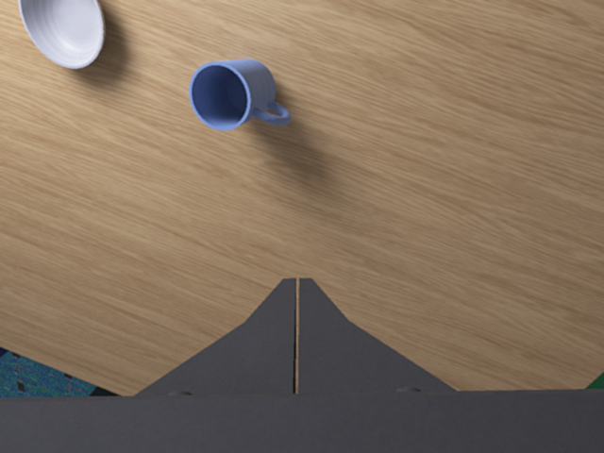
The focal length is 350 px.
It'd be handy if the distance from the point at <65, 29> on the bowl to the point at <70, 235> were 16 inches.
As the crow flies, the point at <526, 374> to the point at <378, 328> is 9.4 inches.
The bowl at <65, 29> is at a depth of 18.2 inches.
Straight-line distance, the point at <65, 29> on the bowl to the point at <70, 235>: 13.3 inches.
